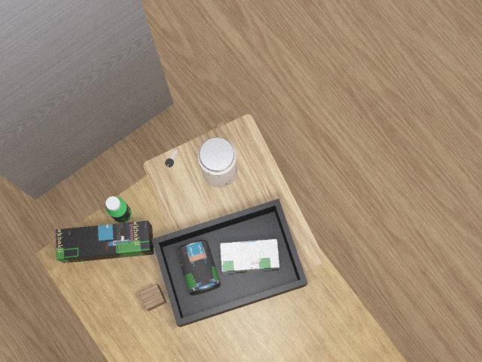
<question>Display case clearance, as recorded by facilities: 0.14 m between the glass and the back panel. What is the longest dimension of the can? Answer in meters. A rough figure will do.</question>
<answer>0.1 m</answer>
